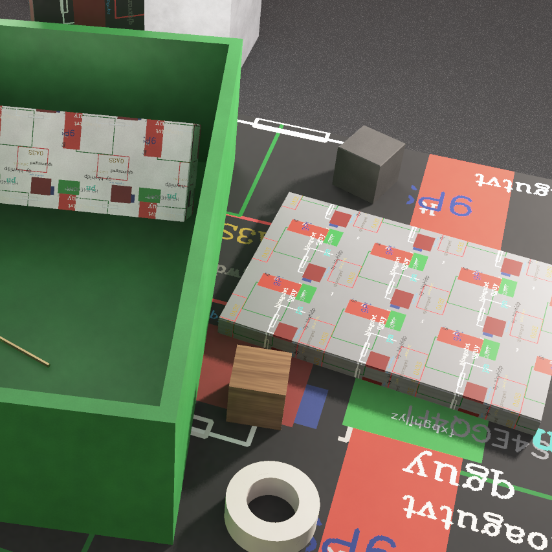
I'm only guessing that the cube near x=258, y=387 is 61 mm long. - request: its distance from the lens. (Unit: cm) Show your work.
True size ≈ 5.1 cm
Edges: (252, 425), (263, 349)
Apparent size = √((263 − 252)² + (425 − 349)²) = 77 px
Focal length ≈ 1020 px
Distance = focal length × true size ÷ apparent size = 1020 × 5.1 ÷ 77 = 67.6 cm
